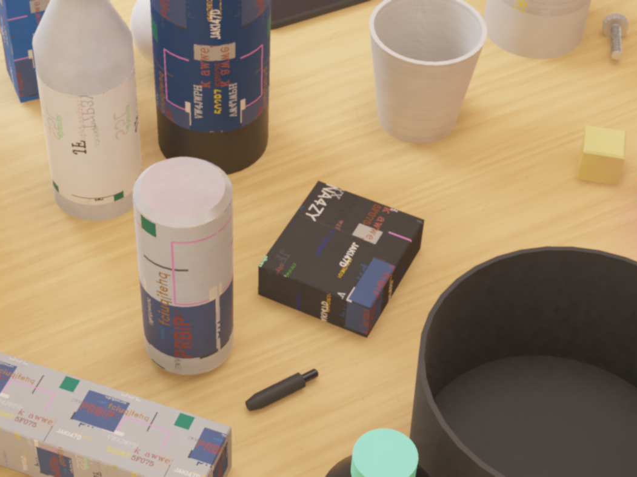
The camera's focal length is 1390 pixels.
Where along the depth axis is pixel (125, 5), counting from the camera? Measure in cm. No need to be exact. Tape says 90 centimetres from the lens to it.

It's 90 centimetres, as stated.

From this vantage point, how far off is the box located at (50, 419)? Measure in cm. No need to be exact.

The depth is 64 centimetres.

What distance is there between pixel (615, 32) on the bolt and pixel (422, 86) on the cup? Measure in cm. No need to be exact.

17 centimetres

